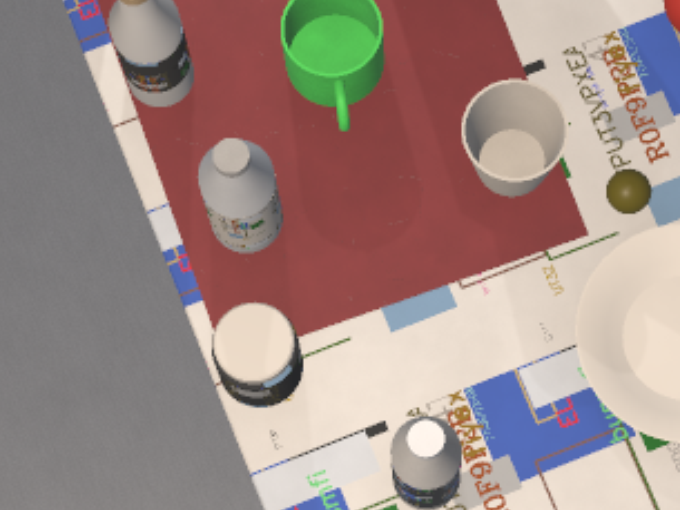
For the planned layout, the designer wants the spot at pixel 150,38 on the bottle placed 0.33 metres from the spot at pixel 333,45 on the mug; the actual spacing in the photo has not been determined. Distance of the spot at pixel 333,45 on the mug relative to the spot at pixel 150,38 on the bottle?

0.22 metres

